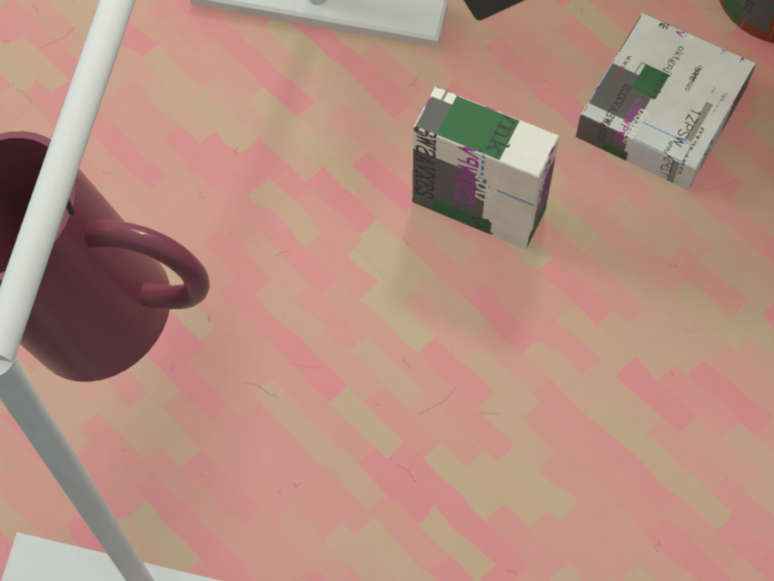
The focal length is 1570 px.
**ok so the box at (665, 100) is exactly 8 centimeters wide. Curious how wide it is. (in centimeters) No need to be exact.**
It's 8 centimeters, as stated.

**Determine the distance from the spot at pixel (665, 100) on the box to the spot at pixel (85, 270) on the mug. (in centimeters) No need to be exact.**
Straight line: 49 centimeters.

